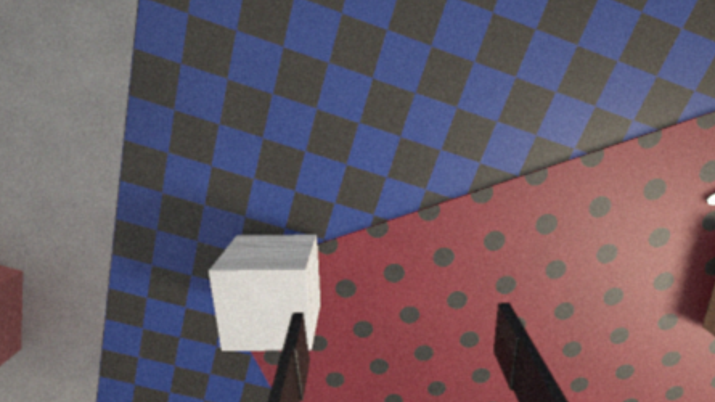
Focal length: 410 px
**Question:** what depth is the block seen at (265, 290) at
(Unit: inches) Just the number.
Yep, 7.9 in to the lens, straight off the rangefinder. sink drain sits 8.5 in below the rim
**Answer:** 7.9

